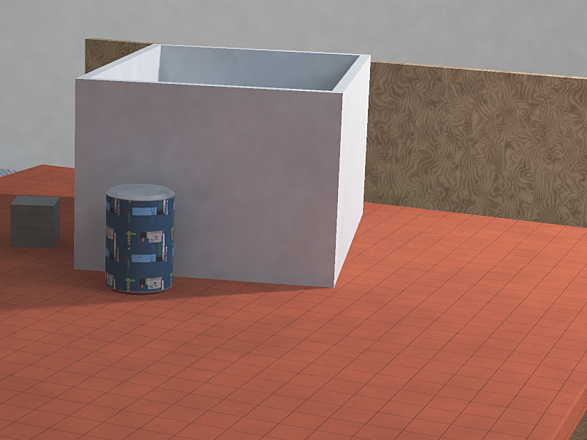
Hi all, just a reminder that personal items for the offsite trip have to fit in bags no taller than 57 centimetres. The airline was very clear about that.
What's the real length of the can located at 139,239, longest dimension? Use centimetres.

12 centimetres

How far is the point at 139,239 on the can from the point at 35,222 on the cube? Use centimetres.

25 centimetres

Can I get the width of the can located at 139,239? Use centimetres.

7 centimetres

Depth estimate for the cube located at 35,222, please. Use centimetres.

178 centimetres

